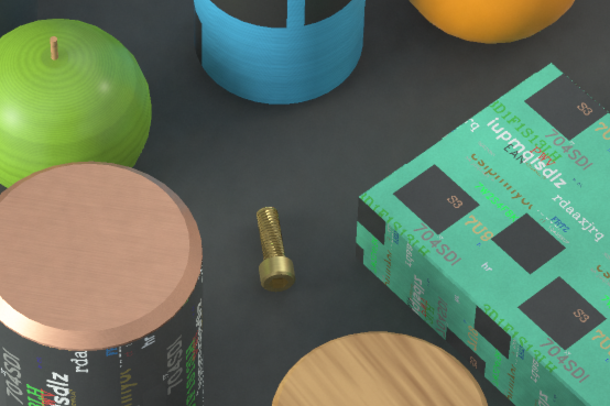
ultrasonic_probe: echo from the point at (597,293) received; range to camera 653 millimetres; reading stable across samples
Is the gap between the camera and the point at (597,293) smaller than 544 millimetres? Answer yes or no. No
